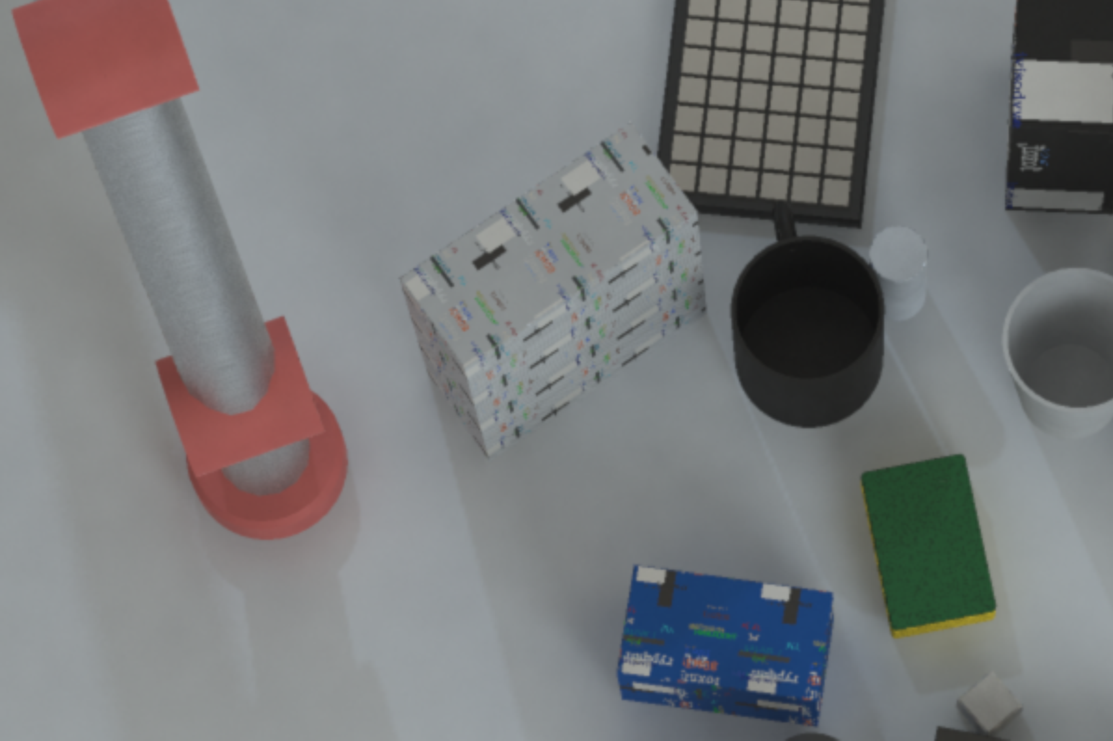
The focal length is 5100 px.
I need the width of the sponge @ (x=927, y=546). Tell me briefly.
Probably around 0.06 m.
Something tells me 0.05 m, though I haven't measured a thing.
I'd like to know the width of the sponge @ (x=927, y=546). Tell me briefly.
Probably around 0.06 m.
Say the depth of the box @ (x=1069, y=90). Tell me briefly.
Close to 3 m.
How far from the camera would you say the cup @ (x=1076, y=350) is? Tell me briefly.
Close to 3.12 m.
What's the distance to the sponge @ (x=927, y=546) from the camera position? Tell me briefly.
It's roughly 3.05 m from the lens.
